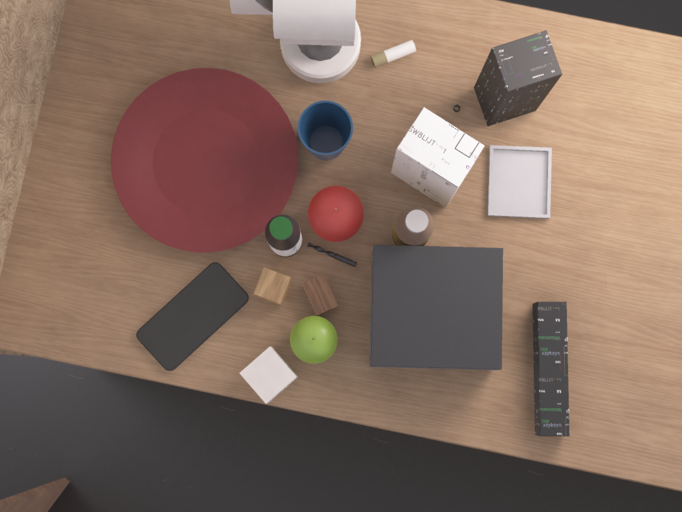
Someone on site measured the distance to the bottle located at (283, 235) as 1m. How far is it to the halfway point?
0.5m
